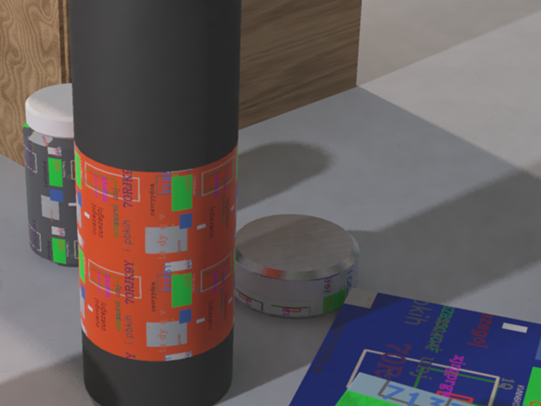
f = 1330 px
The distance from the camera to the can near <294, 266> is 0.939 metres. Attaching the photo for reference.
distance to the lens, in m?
0.939 metres
